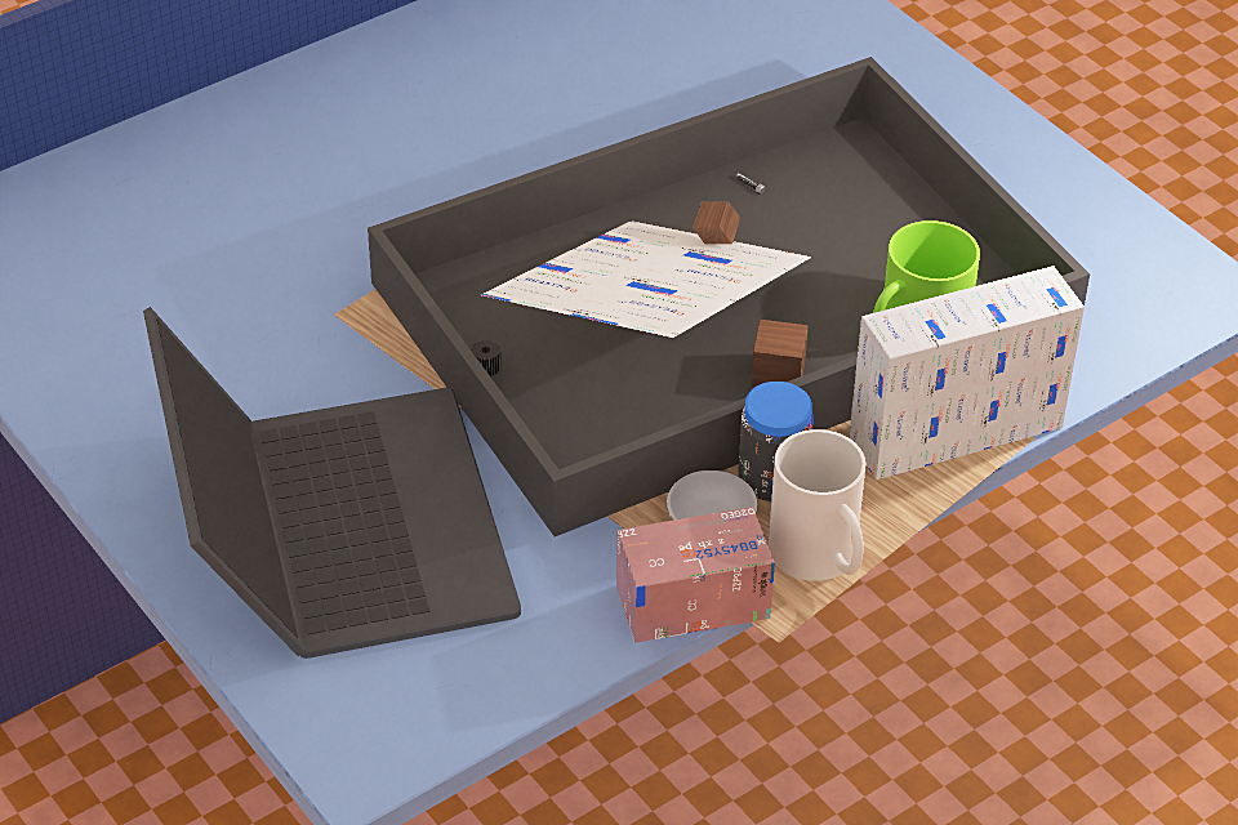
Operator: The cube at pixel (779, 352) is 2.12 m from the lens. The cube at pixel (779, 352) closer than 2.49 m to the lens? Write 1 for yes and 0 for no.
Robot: 1
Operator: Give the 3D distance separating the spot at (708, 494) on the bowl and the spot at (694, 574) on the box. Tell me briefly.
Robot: Straight line: 0.15 m.
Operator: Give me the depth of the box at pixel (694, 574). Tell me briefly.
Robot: 1.92 m.
